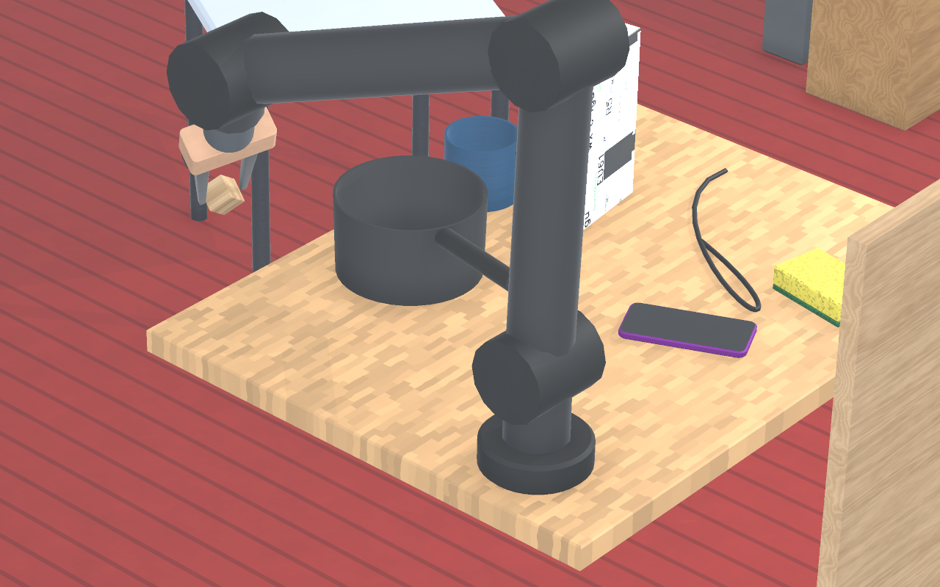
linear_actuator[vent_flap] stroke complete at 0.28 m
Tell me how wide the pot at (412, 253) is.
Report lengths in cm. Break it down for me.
Depth ≈ 362.0 cm
Edges: (334, 233), (486, 228)
Size in the image = √((486 - 334)² + (233 - 228)²) = 152 px
Focal length ≈ 3330 px
True size = depth · size in the image / focal length = 362.0 · 152 / 3330 = 16.5 cm
